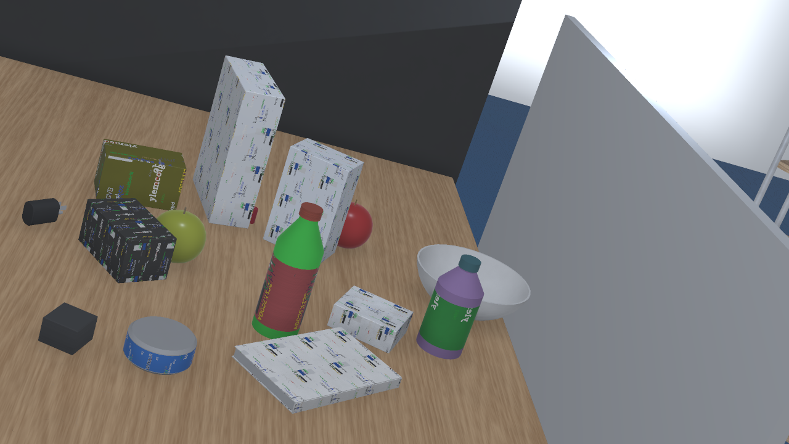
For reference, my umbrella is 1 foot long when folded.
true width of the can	0.3 feet
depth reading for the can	4.4 feet
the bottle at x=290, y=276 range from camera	4.8 feet
